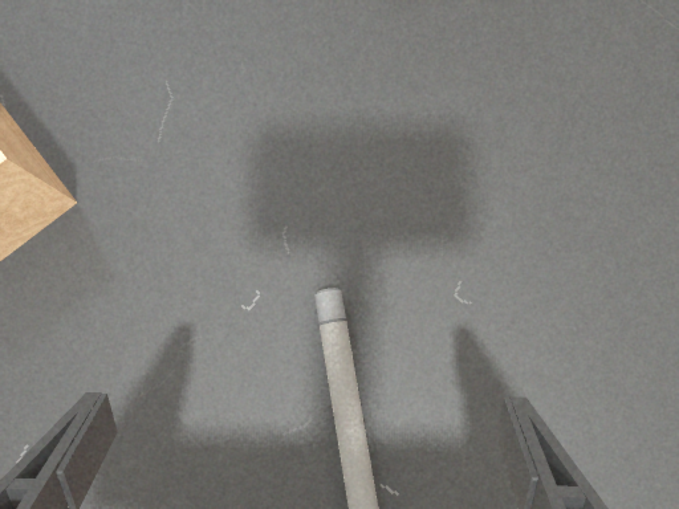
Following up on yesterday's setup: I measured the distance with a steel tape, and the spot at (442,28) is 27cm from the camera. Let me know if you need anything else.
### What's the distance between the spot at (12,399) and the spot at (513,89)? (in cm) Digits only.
26.6

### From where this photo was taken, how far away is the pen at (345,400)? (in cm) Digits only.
22.2

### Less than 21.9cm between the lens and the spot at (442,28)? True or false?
false

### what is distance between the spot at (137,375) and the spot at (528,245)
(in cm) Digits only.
18.1

